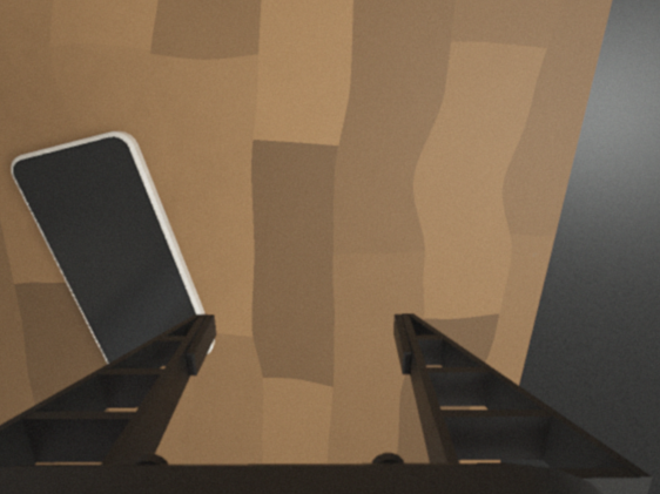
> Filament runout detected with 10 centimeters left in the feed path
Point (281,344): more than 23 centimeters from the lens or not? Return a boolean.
True
